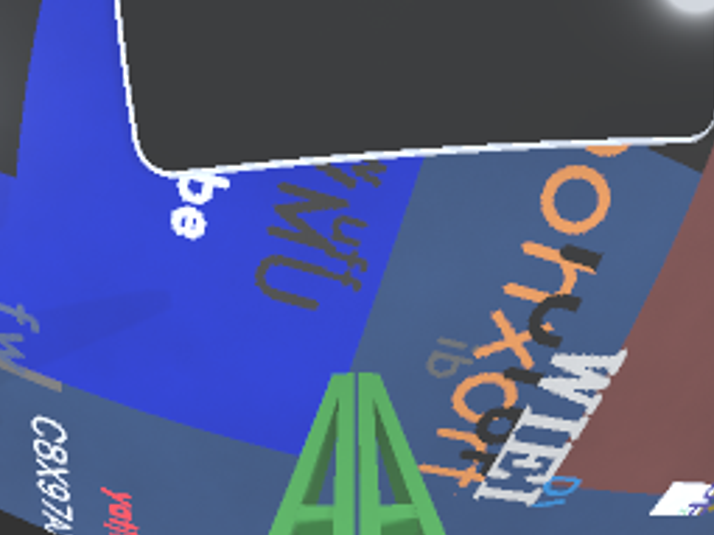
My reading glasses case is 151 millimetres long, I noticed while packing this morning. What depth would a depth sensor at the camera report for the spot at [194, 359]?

The distance between the lens and the spot at [194, 359] is 164 millimetres.

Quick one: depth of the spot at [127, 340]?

In camera coordinates, the spot at [127, 340] has a depth of 161 millimetres.

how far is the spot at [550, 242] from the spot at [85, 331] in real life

A string stretched from the spot at [85, 331] to the spot at [550, 242] would measure 146 millimetres.

